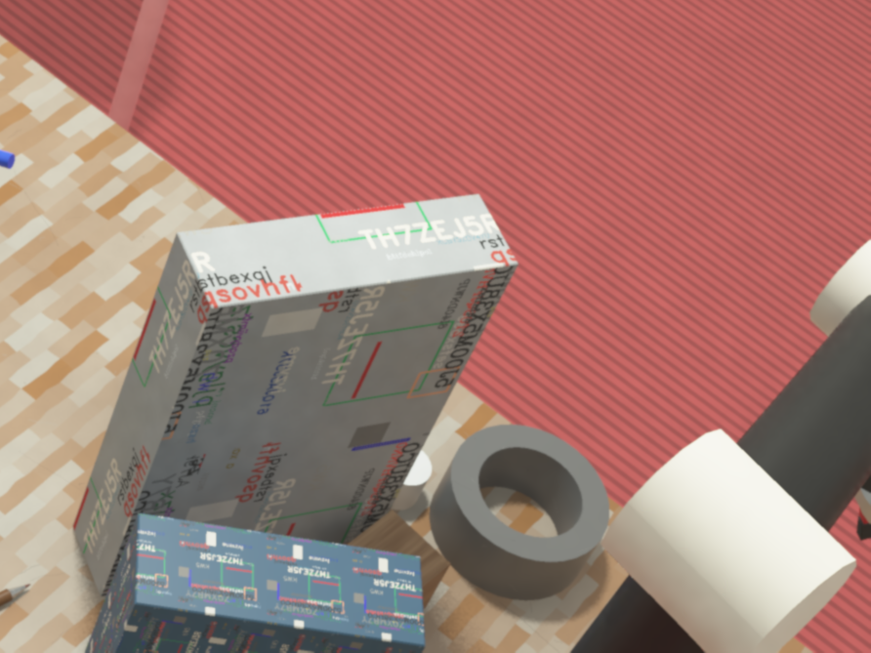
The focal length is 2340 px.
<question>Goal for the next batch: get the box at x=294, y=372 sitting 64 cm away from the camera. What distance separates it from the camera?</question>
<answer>140 cm</answer>
